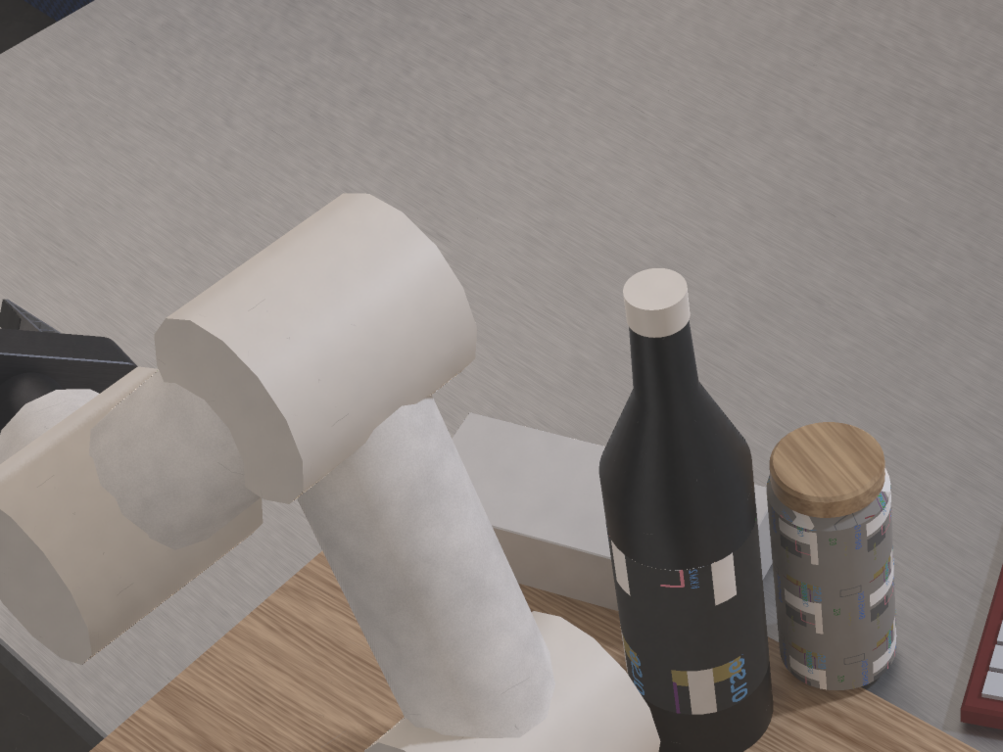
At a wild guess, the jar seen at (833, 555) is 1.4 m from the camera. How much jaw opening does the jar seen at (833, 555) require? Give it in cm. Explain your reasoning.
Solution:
Distance from the camera ≈ 138.0 cm
Edge pixels: (772, 561), (893, 551)
Size in the image = √((893 - 772)² + (561 - 551)²) = 121 px
Focal length ≈ 2650 px
True size = distance from the camera · size in the image / focal length = 138.0 · 121 / 2650 = 6.3 cm
